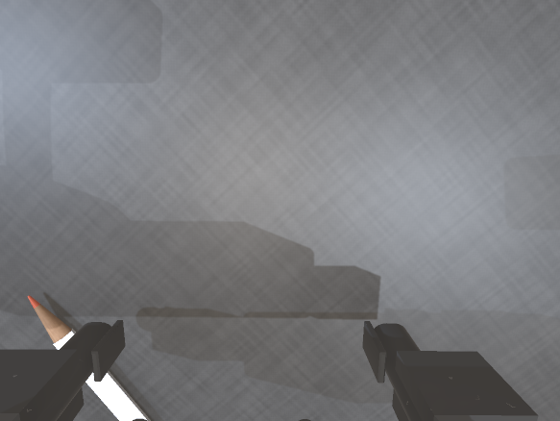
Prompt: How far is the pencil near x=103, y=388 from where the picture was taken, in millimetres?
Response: Estimated at 140 mm.

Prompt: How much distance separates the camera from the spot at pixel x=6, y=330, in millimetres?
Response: Estimated at 143 mm.

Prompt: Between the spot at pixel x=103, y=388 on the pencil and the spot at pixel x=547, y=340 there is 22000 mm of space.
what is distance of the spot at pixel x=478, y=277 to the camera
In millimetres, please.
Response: About 140 mm from the camera.

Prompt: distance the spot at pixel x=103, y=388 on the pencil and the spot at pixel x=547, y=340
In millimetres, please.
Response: I think there's been a mix-up: it looks like 182 mm, not 22000 mm.

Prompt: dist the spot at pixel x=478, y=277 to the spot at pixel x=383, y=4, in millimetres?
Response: Just about 107 mm.

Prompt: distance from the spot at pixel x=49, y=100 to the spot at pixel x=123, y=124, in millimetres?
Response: roughly 27 mm

